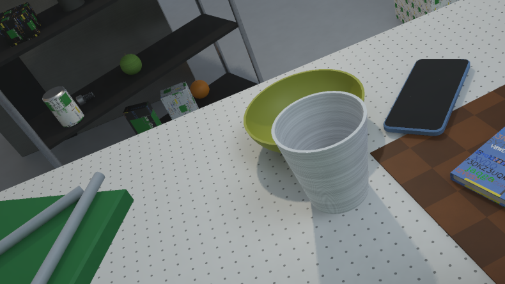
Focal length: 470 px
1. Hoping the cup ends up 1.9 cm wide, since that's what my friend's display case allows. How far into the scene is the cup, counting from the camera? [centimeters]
roughly 40.9 cm
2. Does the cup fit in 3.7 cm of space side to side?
no
